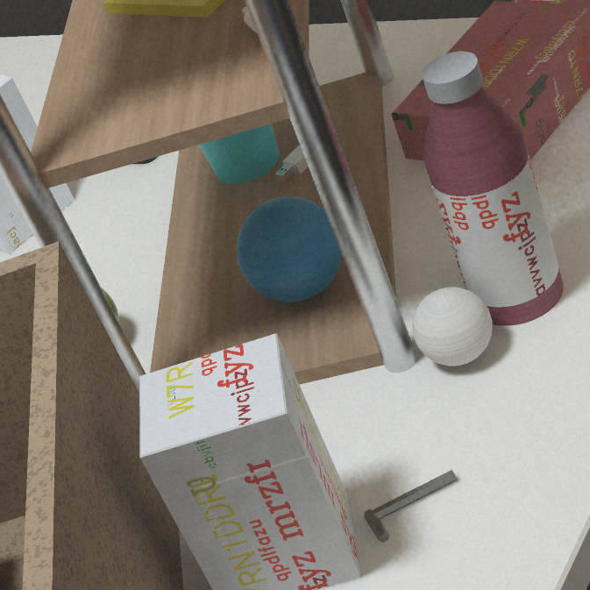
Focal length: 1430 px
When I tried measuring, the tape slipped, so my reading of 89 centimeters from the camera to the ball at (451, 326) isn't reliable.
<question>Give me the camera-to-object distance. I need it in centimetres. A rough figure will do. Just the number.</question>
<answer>80</answer>
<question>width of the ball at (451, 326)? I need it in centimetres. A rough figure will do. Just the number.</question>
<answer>4</answer>
